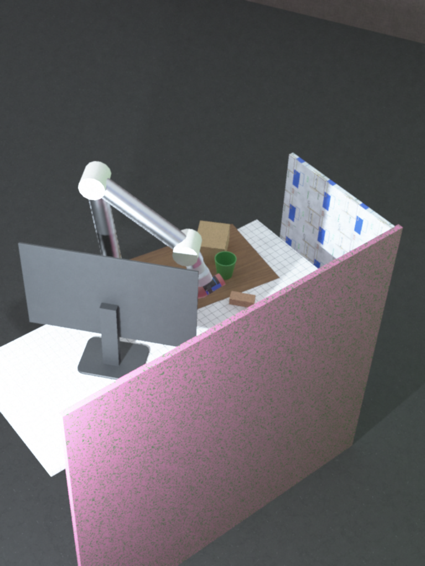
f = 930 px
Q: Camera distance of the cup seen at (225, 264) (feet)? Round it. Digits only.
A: 12
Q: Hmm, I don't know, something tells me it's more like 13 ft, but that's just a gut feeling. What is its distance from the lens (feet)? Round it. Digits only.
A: 12
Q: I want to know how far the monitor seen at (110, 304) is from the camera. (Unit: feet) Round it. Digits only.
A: 10
